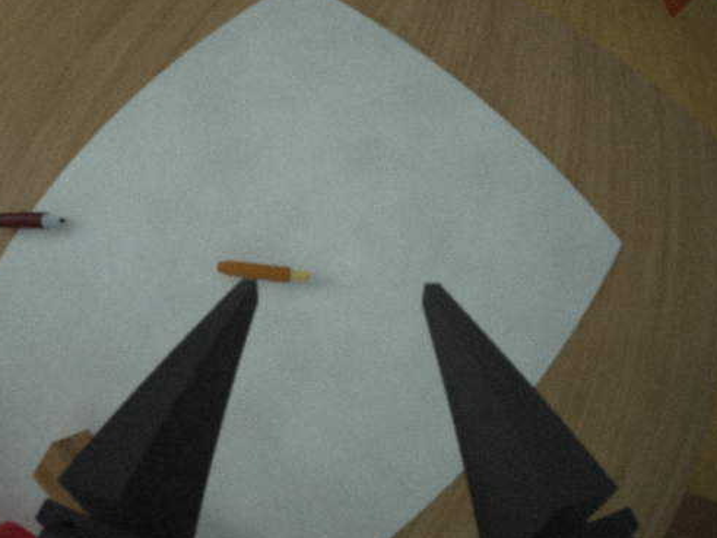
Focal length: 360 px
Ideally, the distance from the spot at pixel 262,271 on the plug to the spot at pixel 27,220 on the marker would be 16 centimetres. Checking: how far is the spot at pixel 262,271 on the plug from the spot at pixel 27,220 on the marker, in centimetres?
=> About 19 centimetres.
